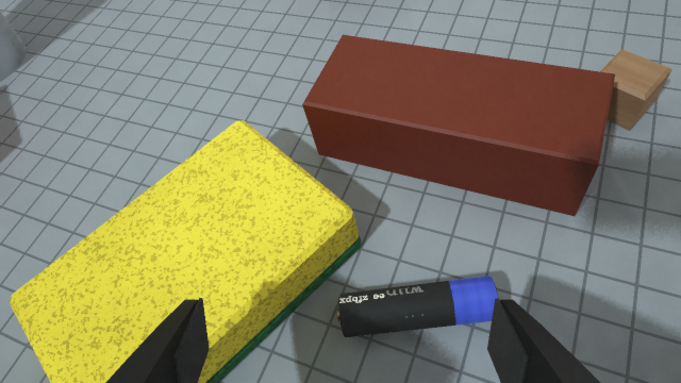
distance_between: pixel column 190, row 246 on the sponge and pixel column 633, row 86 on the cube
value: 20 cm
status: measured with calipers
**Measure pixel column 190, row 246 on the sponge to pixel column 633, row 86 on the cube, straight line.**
20 cm

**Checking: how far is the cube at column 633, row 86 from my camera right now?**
21.1 cm

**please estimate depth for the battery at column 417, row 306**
18 cm

